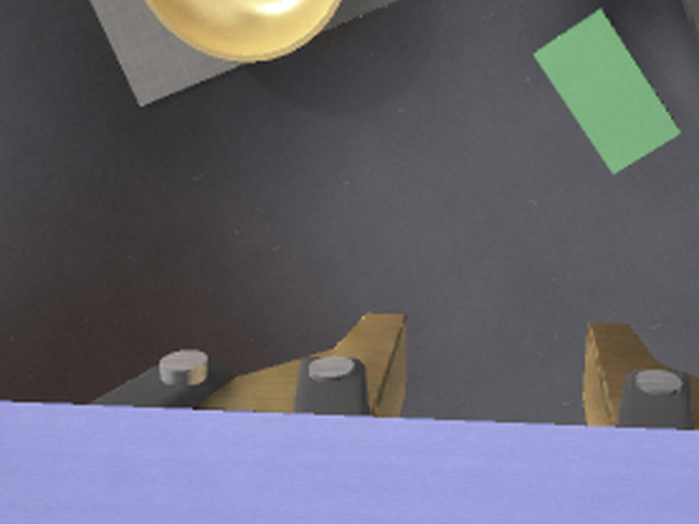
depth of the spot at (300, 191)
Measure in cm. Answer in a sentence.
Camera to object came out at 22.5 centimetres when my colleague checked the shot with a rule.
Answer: The camera is 22.5 centimetres from the spot at (300, 191).
